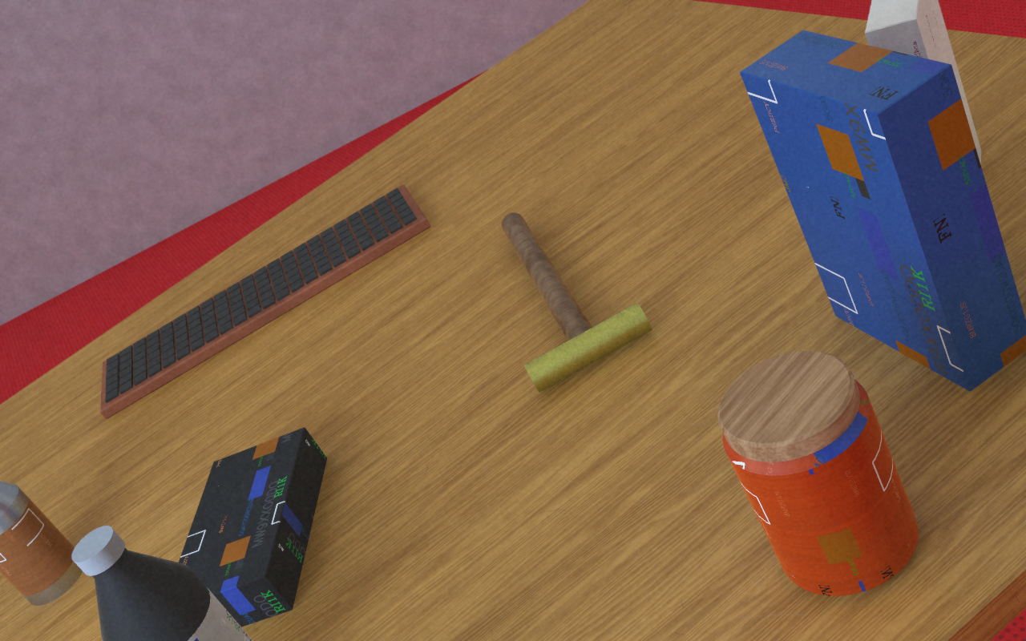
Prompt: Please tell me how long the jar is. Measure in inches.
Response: 5.7

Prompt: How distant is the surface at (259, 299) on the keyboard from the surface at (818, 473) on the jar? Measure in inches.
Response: 35.3

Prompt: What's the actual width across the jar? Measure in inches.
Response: 3.2

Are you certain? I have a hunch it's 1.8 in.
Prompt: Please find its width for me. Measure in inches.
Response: 3.2

